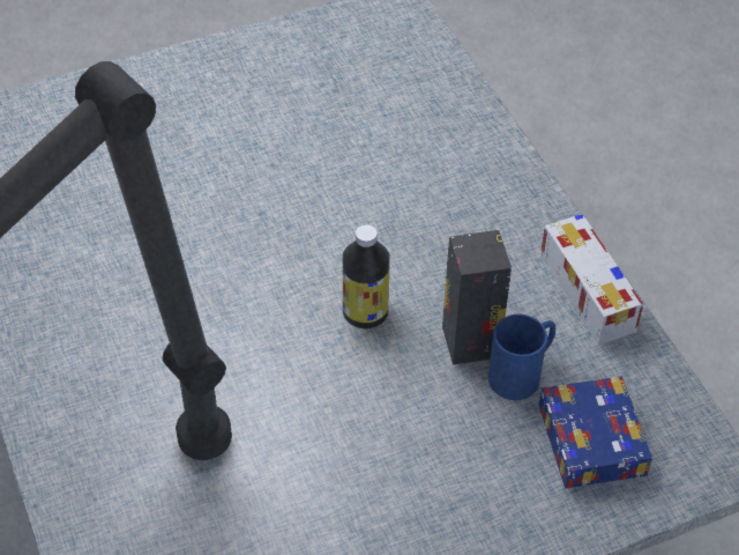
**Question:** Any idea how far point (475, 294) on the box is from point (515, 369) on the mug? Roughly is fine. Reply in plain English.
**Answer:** I'd say 12 centimeters.

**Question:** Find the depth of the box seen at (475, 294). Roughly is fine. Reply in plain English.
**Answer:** Approximately 197 centimeters.

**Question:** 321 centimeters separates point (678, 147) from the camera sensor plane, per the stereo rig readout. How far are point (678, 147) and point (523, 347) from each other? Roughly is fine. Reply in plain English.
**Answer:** It comes to 139 centimeters.

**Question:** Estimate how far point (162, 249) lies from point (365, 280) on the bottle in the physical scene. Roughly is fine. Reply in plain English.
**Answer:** I get 45 centimeters.

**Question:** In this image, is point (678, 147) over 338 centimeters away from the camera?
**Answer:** No.

